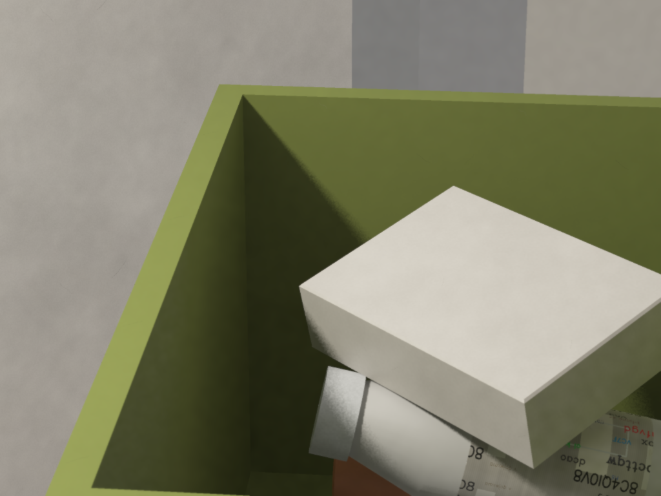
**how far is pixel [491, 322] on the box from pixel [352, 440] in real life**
63 millimeters.

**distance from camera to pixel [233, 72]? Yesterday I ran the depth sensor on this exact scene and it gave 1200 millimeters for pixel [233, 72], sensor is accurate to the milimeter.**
1200 millimeters.

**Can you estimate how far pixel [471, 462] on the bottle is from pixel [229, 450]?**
131 millimeters.

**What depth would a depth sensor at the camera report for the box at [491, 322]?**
599 millimeters.

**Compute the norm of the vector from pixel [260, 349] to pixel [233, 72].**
468 millimeters.

